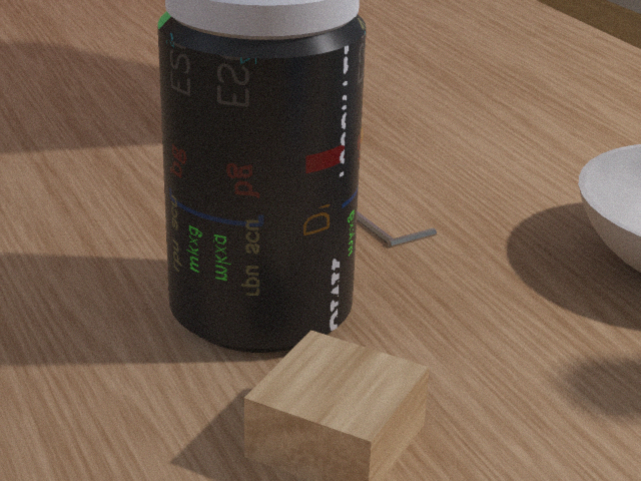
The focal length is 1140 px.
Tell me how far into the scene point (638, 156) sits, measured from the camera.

About 22.4 in

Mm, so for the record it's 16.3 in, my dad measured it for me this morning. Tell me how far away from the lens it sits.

16.3 in

